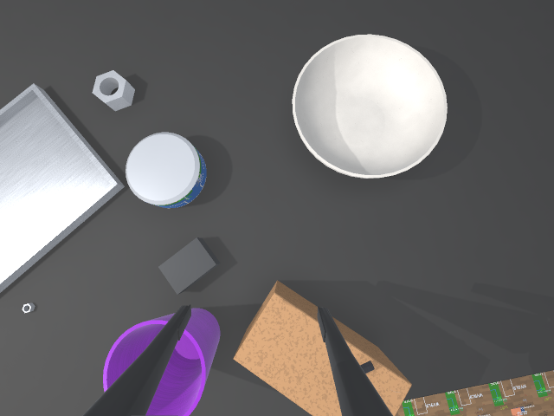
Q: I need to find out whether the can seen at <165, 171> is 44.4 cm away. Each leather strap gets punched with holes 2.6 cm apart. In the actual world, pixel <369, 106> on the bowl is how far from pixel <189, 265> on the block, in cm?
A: Straight line: 28.8 cm.
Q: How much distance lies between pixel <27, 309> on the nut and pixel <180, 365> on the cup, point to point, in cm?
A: They're about 19.9 cm apart.
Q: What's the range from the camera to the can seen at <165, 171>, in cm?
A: About 29.7 cm.
